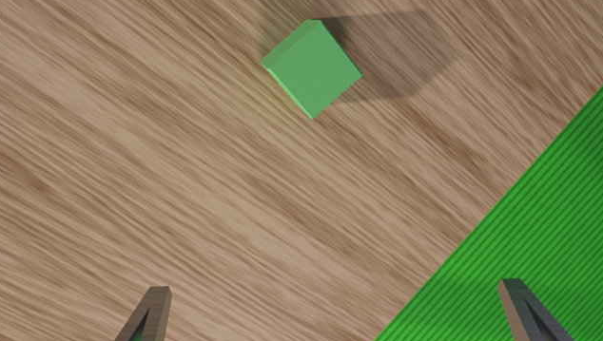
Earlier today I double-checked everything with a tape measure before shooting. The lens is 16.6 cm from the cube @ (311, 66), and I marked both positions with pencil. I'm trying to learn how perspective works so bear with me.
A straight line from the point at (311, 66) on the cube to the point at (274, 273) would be 10.3 cm long.
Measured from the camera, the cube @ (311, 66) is 16.6 cm away.
